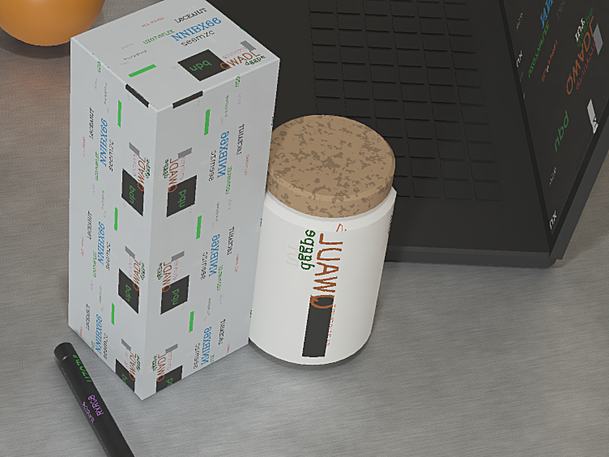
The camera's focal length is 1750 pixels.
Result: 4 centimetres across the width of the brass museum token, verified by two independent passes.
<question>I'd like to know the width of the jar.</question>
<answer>That'd be about 6.8 centimetres.</answer>
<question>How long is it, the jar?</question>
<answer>around 13.9 centimetres</answer>
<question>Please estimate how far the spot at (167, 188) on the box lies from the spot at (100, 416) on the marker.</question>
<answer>Close to 14.5 centimetres.</answer>
